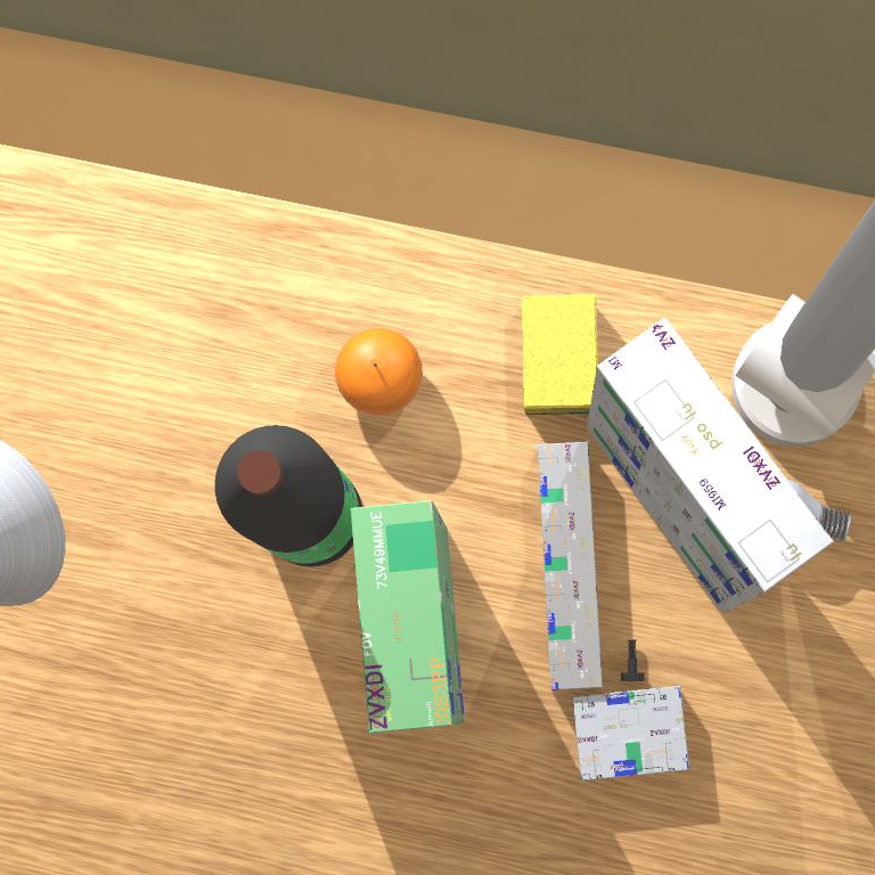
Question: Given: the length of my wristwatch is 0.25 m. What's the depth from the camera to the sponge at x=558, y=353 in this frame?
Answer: 1.62 m

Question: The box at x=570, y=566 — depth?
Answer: 1.6 m

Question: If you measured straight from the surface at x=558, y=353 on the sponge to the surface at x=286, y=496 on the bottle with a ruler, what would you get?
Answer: 0.34 m

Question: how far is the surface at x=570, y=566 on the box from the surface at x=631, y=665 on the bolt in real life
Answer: 0.1 m

